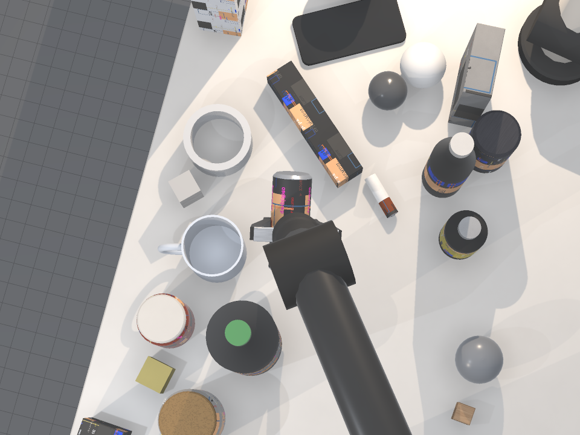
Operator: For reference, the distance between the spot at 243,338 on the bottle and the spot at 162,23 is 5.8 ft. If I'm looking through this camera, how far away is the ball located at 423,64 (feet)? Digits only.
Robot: 7.1
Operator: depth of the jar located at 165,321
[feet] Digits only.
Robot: 6.7
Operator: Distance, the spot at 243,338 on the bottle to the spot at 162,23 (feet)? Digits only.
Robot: 5.8
